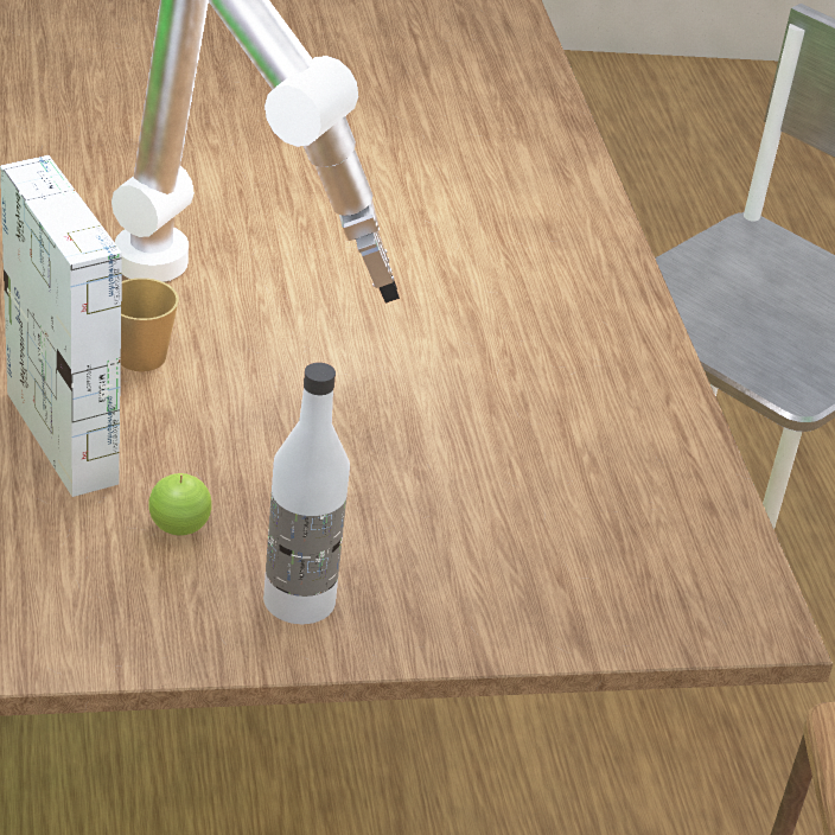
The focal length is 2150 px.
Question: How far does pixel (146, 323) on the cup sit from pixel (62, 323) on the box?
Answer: 0.26 metres

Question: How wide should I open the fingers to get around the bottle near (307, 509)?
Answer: 0.07 metres

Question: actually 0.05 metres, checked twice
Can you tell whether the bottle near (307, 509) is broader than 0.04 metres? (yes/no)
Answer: yes

